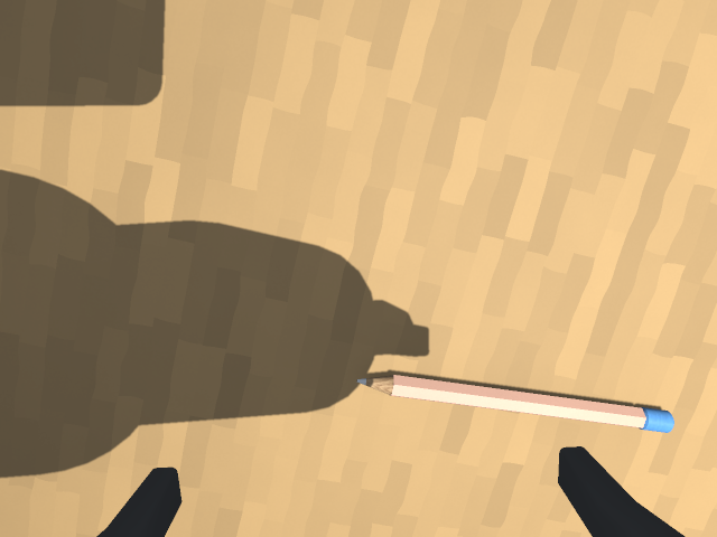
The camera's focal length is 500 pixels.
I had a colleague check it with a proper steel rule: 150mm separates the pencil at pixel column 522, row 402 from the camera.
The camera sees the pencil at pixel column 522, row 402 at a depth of 150mm.
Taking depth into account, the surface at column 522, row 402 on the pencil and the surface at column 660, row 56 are 103mm apart.
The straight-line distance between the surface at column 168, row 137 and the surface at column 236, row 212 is 26mm.
